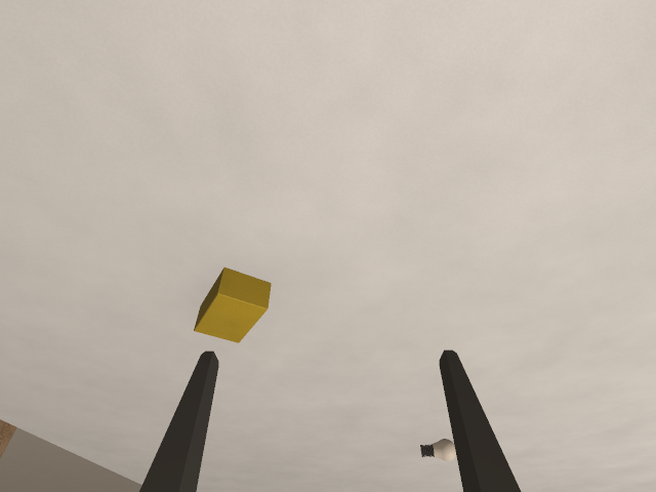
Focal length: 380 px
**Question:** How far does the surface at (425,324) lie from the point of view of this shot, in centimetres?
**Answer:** 22.9 cm

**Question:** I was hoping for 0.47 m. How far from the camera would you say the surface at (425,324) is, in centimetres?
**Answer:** 22.9 cm

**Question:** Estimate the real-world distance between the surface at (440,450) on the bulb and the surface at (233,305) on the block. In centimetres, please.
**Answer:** 30.5 cm

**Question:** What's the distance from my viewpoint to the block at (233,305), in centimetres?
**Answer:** 18.6 cm

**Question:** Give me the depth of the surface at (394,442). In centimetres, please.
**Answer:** 39.9 cm

